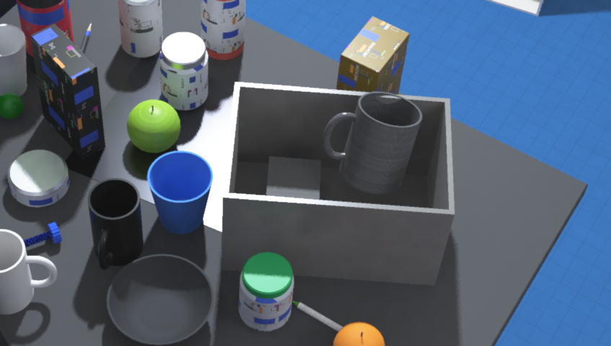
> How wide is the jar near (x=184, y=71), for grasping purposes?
approximately 7 cm
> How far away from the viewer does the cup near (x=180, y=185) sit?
approximately 170 cm
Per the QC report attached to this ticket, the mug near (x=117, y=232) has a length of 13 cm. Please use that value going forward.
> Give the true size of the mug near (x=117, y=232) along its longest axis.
13 cm
